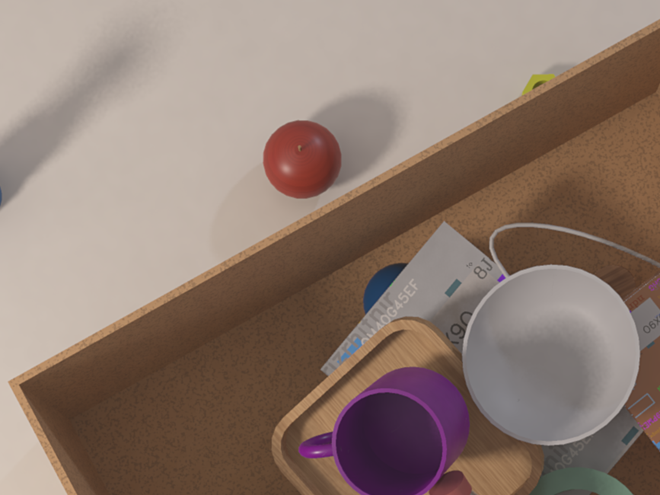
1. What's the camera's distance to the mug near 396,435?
Around 1.5 m.
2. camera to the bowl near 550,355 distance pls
Looks like 1.5 m.
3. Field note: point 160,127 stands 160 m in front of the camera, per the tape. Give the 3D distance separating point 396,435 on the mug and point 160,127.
It comes to 0.4 m.
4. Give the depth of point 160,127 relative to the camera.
About 1.7 m, going by the photo. Is 160 m a typo?
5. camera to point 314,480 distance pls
Estimated at 1.5 m.
